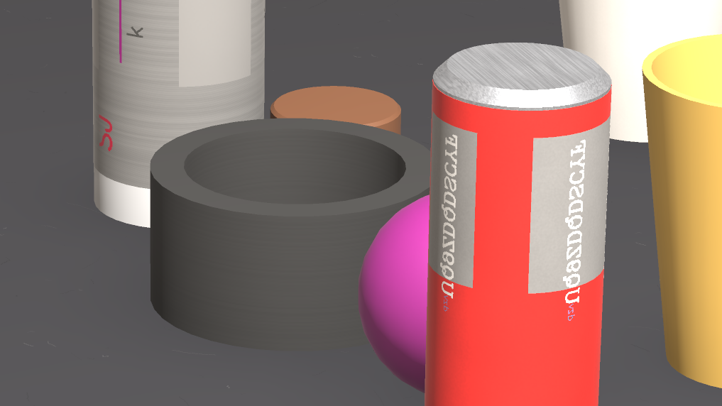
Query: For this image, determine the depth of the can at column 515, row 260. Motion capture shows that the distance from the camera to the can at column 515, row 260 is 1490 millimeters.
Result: 1490 millimeters
